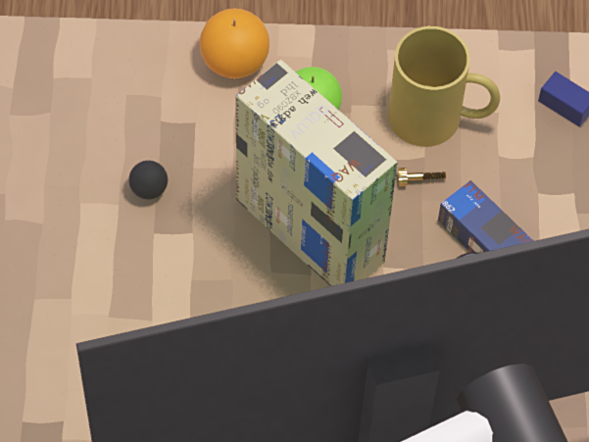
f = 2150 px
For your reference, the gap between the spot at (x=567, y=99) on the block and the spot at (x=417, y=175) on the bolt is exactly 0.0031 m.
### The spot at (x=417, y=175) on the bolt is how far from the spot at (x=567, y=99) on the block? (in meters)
Roughly 0.18 m. The 0.0031 m figure must have the wrong number or unit.

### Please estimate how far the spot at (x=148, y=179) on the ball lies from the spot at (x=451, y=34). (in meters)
about 0.34 m

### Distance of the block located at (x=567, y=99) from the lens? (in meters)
about 2.23 m

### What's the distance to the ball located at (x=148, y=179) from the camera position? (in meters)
about 2.16 m

